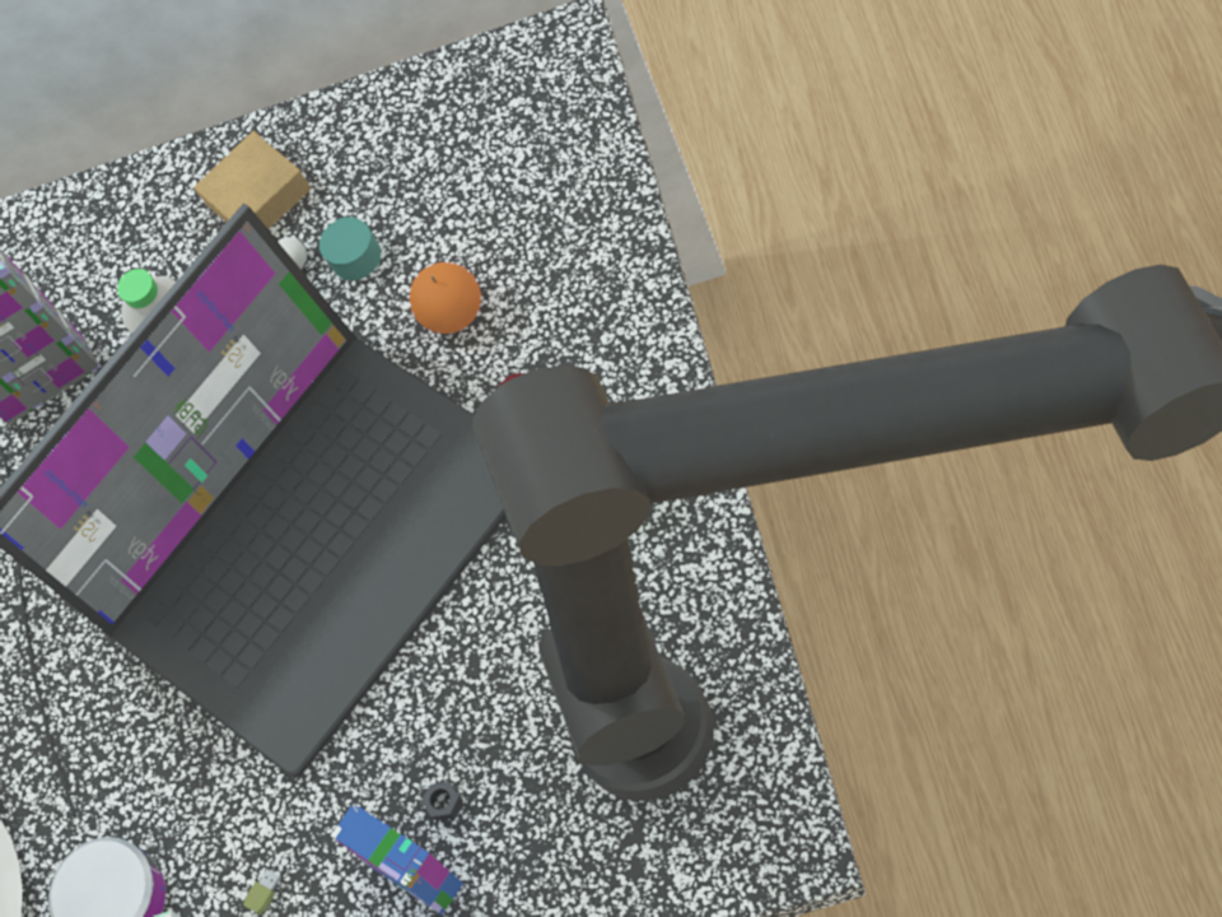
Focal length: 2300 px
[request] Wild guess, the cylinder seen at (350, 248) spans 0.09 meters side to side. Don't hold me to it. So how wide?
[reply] 0.04 meters
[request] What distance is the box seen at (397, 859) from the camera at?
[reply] 1.66 meters
